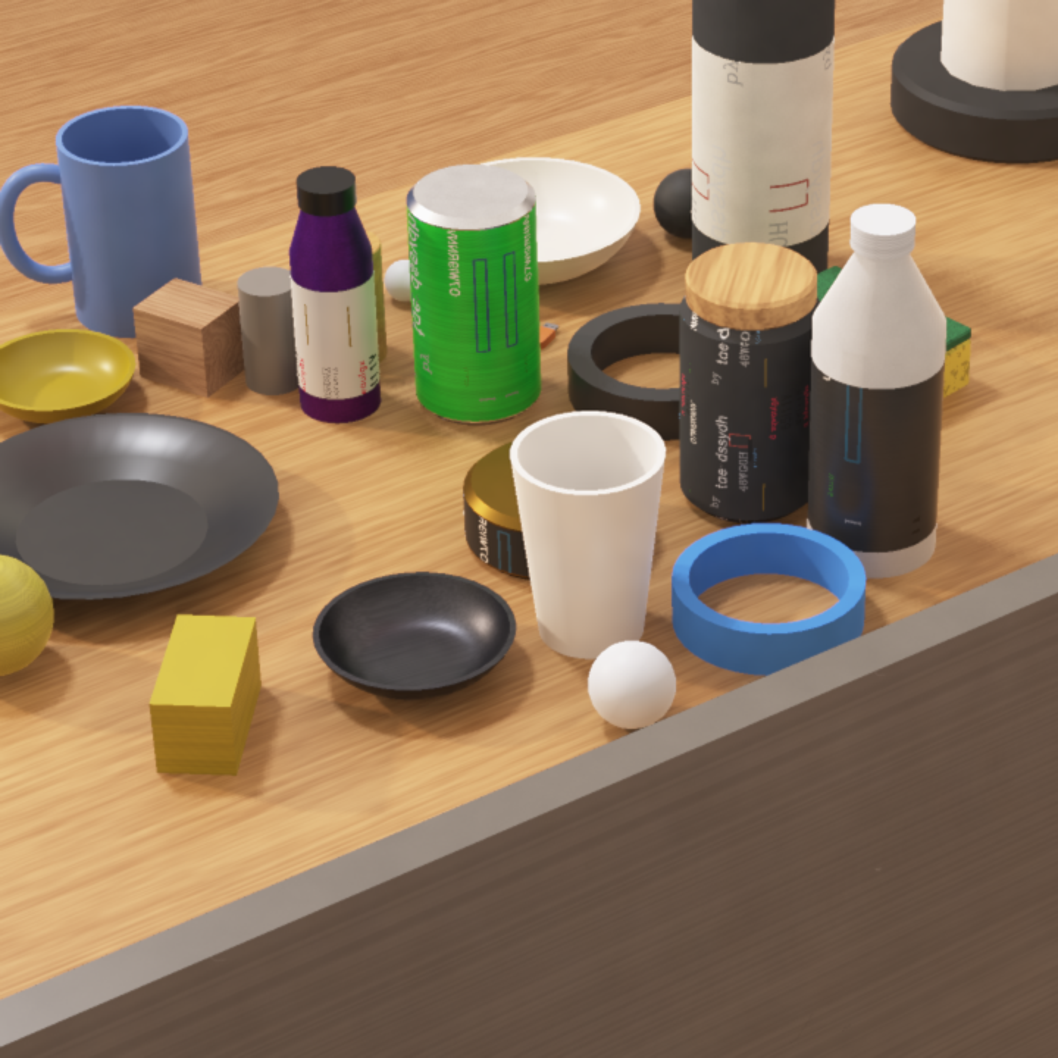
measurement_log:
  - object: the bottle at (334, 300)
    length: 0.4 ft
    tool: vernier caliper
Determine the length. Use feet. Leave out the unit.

0.4

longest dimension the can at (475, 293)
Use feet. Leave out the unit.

0.4

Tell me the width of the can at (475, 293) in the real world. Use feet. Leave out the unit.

0.2

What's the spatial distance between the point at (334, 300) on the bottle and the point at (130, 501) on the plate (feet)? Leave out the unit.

0.4

